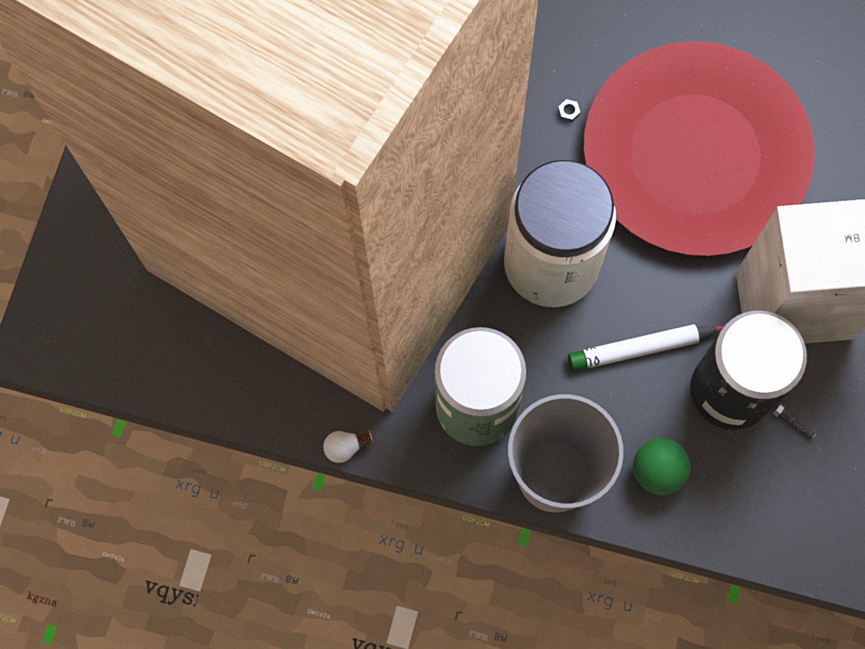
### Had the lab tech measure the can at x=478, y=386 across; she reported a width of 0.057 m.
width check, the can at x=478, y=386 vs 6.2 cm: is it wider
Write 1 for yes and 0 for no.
0

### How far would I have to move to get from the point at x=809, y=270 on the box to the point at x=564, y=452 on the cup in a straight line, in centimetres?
22.2 cm

